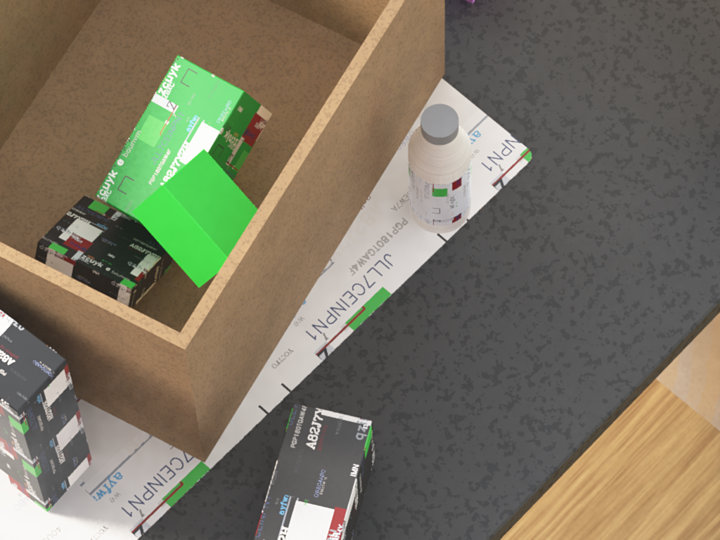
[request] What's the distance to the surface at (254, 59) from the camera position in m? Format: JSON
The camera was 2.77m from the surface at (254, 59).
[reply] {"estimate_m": 2.77}
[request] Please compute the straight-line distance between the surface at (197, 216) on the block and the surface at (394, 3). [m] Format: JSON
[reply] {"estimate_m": 0.22}
